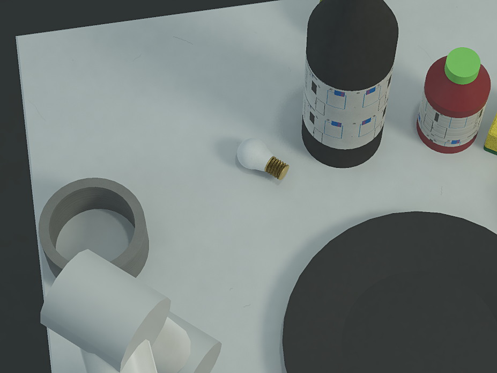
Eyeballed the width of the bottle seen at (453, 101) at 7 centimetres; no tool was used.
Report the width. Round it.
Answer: 6 centimetres
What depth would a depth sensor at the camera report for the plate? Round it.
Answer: 131 centimetres
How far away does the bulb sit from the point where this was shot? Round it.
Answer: 135 centimetres
